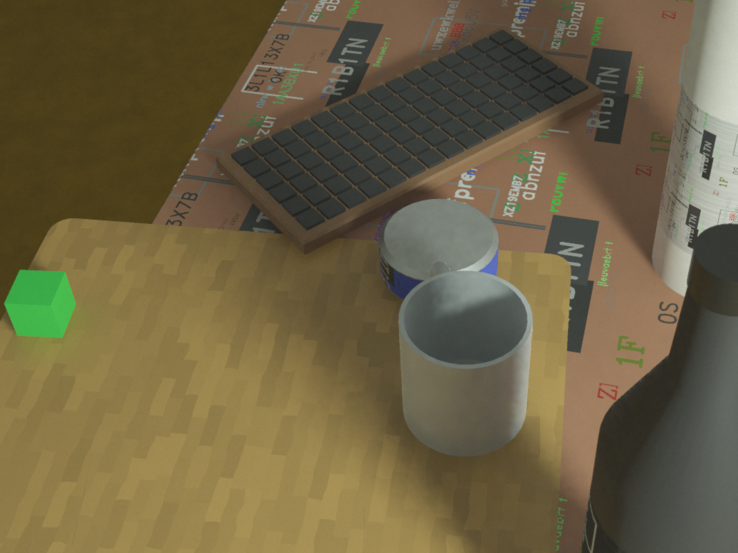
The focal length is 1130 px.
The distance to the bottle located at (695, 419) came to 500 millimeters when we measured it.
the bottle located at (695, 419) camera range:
500 millimeters
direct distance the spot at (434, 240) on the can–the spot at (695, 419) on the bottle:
440 millimeters
